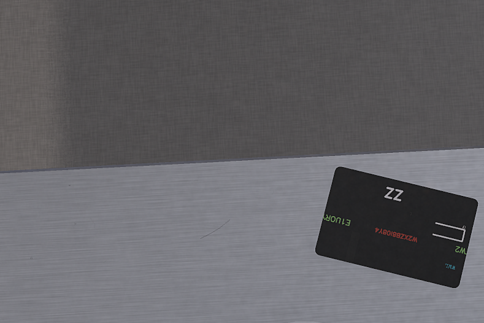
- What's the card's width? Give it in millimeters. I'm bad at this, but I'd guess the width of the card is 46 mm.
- Roughly 54 mm.
